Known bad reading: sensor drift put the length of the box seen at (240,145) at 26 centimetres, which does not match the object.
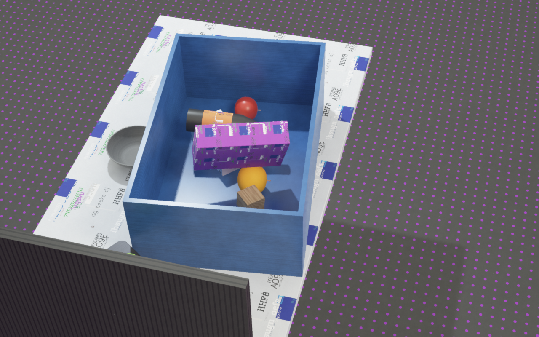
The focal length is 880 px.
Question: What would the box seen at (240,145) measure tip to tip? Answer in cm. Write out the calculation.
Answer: Distance ≈ 207.5 cm
Opposite edges: (192, 148), (289, 142)
Apparent span = √((289 - 192)² + (148 - 142)²) = 97 px
Actual span = distance · apparent span / focal length = 207.5 · 97 / 880 = 22.9 cm
